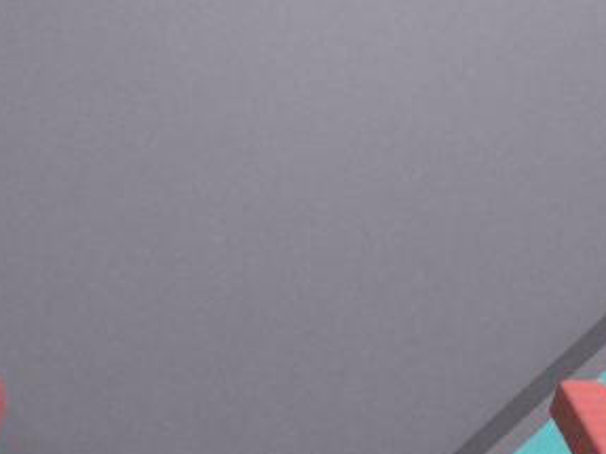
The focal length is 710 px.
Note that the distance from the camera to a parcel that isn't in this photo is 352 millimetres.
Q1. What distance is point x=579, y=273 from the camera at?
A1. 231 millimetres

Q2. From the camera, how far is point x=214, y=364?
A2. 218 millimetres

